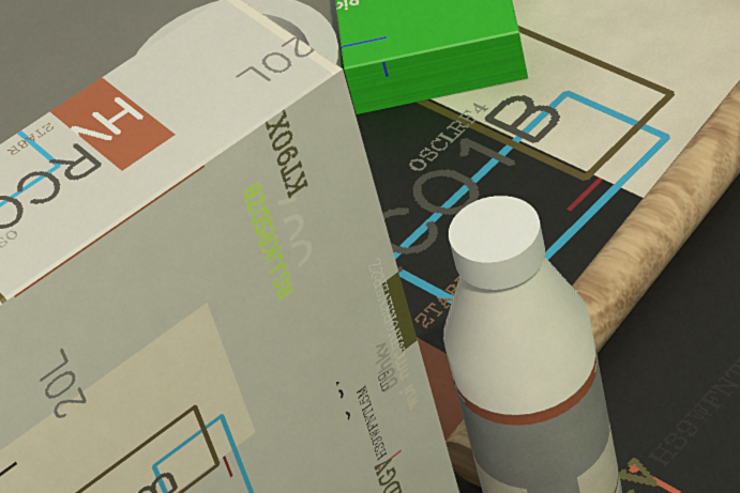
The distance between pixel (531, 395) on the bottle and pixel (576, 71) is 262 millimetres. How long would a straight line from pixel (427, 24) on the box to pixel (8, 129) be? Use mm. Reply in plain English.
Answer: It comes to 187 millimetres.
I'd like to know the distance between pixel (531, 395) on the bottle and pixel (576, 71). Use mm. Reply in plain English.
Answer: It's 262 millimetres.
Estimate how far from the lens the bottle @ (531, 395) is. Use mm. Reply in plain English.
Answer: It's 629 millimetres away.
